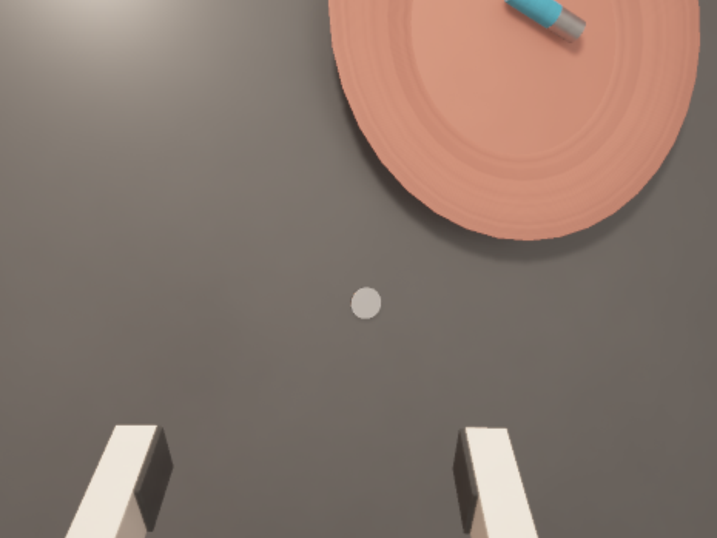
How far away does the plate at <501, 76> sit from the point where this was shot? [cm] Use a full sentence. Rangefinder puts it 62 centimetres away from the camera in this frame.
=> The depth of the plate at <501, 76> is 62 centimetres.
